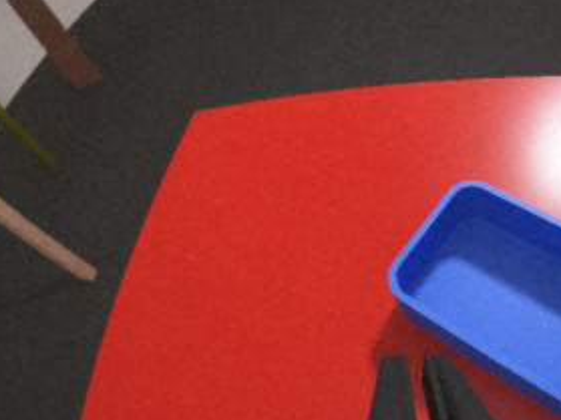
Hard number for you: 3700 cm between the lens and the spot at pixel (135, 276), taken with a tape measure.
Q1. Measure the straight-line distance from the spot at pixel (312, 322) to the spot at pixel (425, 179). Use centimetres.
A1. My estimate is 10.7 cm.

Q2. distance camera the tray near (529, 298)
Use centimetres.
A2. 17.5 cm, roughly.

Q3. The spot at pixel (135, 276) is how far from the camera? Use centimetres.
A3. It looks closer to 29.9 cm, so I'd double-check that 3700 cm.

